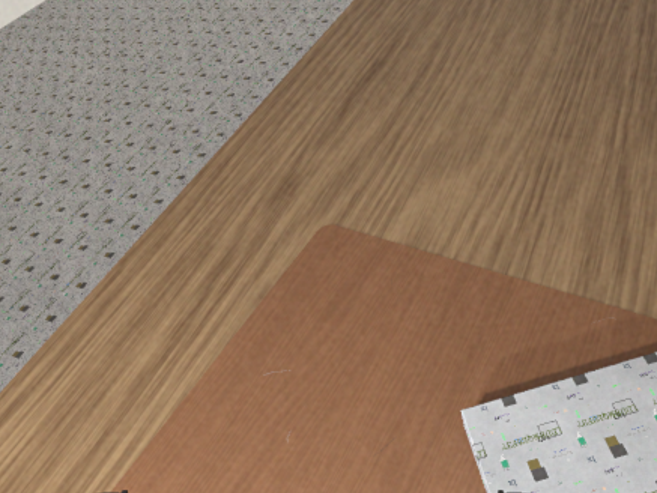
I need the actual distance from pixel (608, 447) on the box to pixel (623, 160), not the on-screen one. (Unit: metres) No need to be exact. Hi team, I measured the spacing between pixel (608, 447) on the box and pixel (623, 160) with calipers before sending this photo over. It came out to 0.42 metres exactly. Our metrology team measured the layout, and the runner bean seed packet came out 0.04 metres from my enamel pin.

0.42

